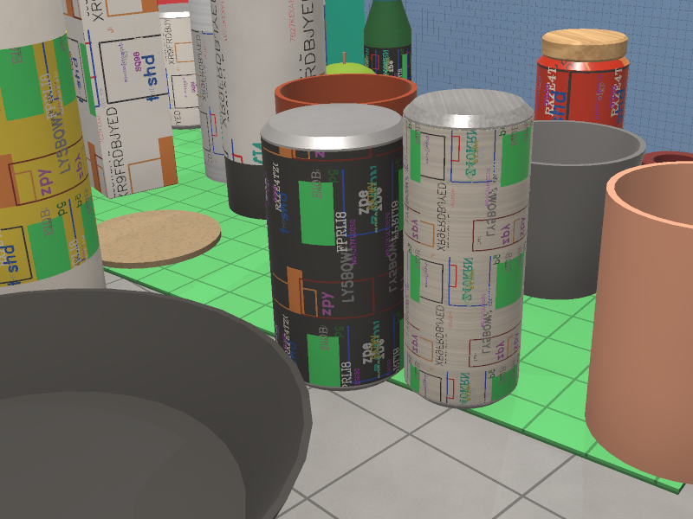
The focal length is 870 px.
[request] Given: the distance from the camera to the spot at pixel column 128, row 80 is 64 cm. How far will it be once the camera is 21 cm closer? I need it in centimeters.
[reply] That would be 43 cm.
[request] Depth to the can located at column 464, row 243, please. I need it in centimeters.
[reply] That's 35.2 cm.
